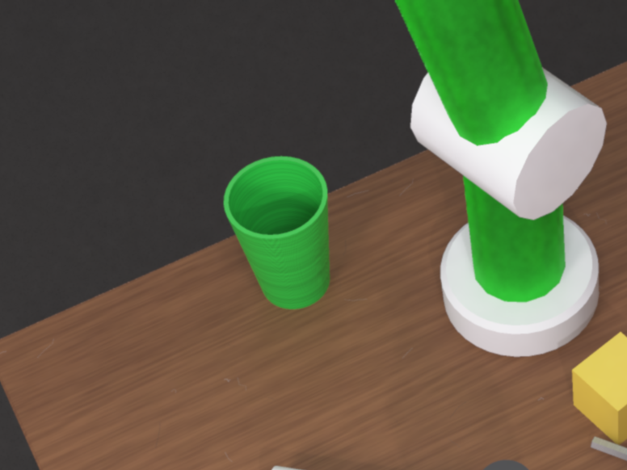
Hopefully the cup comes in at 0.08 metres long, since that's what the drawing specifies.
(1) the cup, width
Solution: Measured across, the cup comes to 0.06 metres.
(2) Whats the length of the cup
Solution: The overall length of the cup works out to 0.11 metres.
